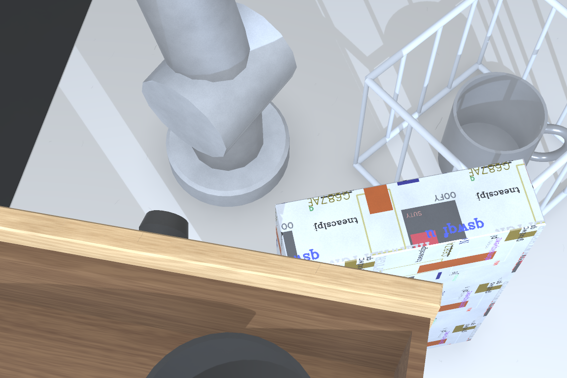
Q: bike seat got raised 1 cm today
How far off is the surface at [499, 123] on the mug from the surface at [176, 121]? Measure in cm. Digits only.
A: 36
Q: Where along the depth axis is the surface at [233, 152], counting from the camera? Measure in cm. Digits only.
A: 92
